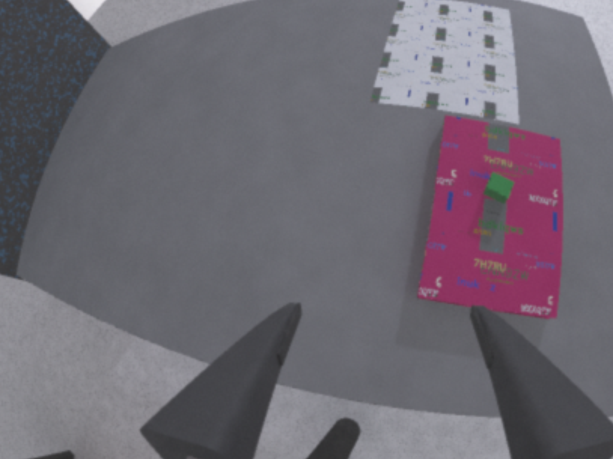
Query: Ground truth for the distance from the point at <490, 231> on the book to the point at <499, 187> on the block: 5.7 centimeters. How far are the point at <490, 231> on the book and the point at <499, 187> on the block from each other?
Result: 5.7 centimeters
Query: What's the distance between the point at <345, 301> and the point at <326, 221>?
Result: 11.4 centimeters
